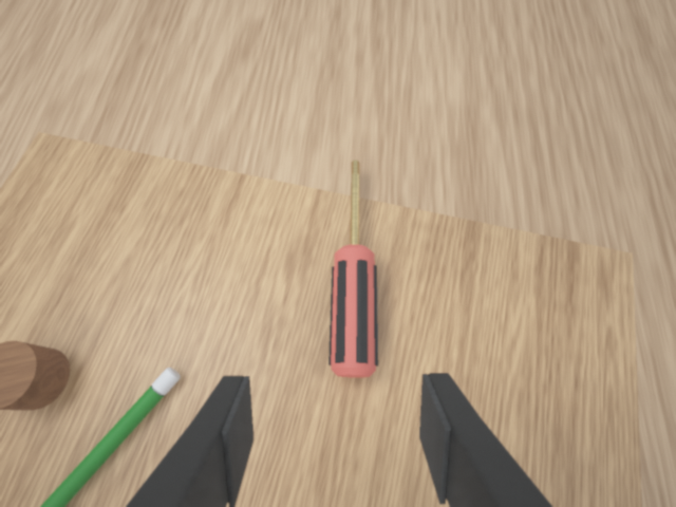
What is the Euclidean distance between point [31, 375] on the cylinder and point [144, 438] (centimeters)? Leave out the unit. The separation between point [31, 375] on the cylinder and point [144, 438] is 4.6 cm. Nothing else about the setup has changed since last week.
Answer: 4.6
